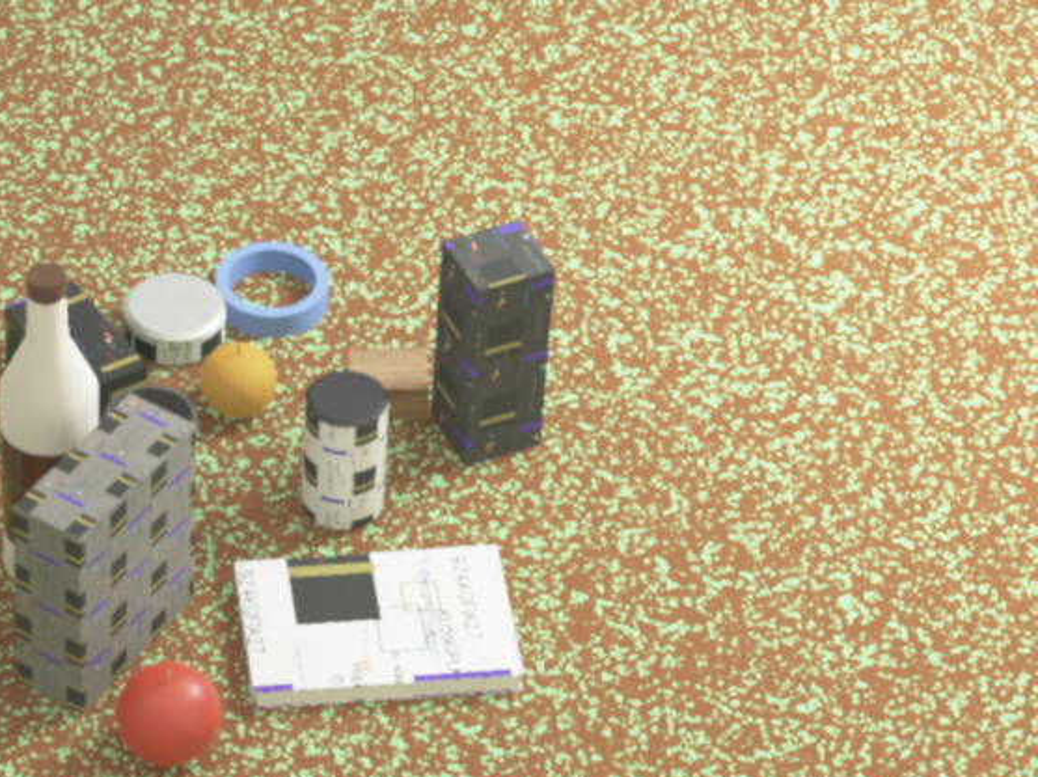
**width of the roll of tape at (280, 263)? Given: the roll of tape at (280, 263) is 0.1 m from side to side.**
0.1 m

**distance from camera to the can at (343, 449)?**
3.7 m

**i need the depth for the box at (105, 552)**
3.6 m

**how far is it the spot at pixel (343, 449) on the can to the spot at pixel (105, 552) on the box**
0.3 m

